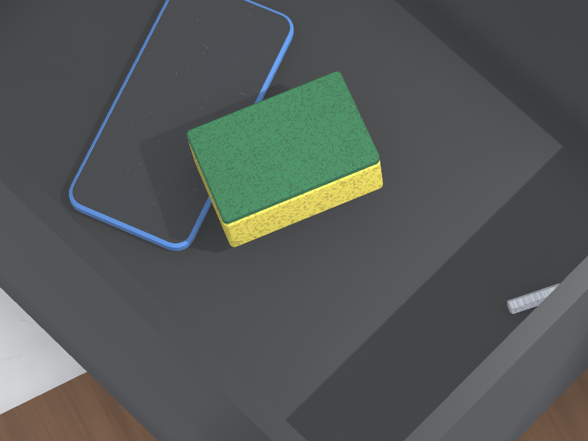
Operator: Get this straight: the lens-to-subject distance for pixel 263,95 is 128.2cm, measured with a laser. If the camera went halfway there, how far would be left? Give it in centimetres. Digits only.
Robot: 64.1
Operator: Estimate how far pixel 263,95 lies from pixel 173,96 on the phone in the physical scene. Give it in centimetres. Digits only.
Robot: 5.1
